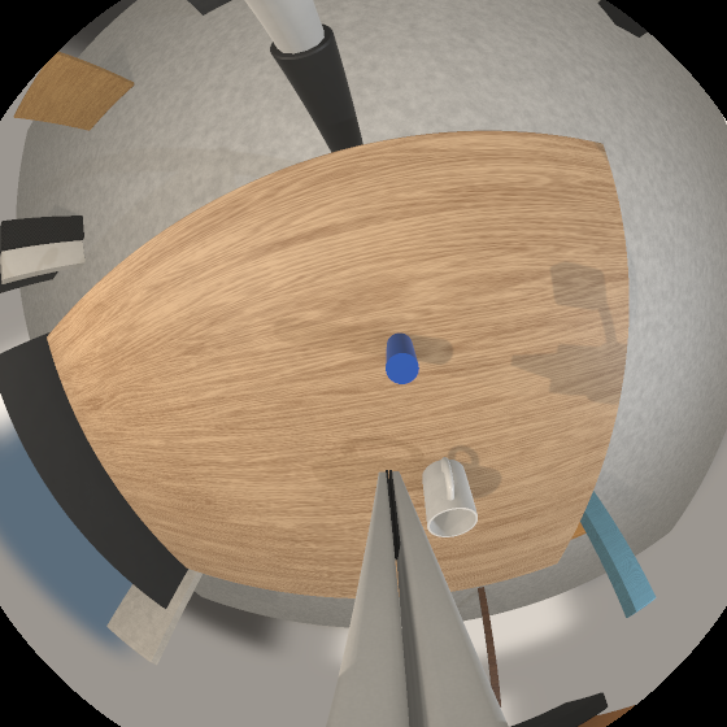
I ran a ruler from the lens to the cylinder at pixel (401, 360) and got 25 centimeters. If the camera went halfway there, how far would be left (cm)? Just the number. 12.5
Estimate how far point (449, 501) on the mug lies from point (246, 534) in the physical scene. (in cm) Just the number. 49.7
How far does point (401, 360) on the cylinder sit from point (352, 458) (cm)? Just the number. 21.1
